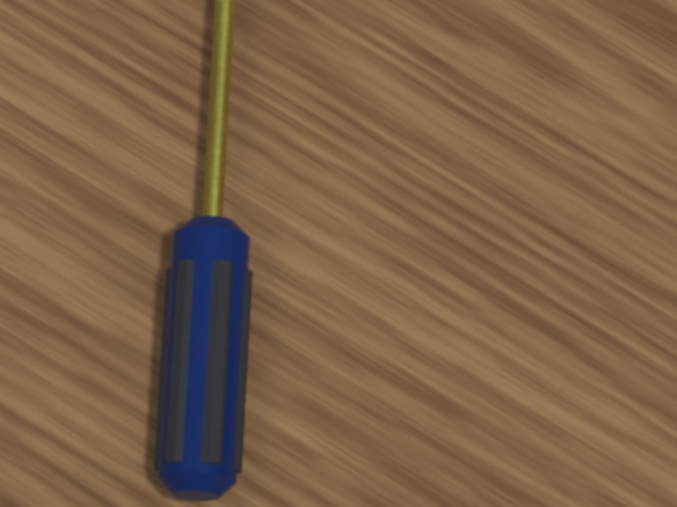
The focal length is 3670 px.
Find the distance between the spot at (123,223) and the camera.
735 millimeters
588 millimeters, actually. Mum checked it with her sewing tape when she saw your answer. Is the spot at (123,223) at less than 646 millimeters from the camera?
yep
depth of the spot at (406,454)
578 millimeters
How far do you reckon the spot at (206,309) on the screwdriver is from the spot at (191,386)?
12 millimeters
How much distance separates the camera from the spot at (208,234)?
574 millimeters
